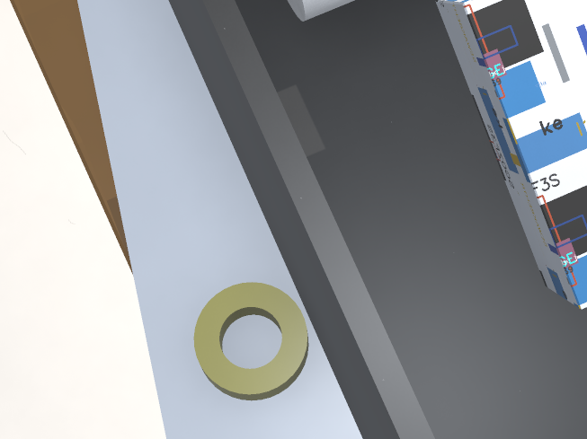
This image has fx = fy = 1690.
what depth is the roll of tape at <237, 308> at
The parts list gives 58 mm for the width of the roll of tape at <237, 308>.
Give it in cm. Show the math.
Actual size: about 5.8 cm (as stated)
Opposite edges: (194, 341), (307, 341)
Size in the image = 307 - 194 = 113 px
Distance = focal length * actual size / size in the image = 1690 * 5.8 / 113 = 86.7 cm
